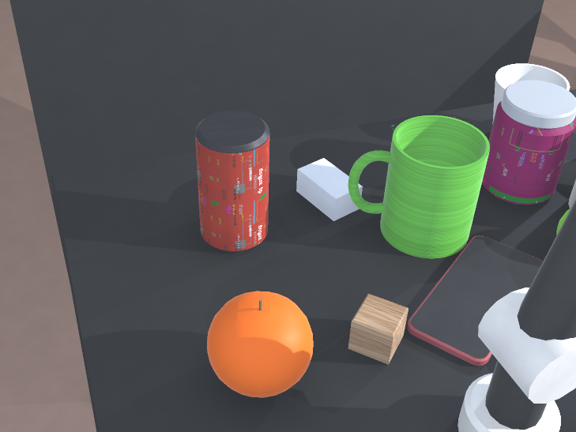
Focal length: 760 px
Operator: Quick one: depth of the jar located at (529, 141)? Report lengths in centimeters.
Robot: 74.5 cm
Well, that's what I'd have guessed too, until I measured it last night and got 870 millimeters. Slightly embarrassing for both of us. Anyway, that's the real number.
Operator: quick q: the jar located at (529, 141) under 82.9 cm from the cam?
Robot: Nope
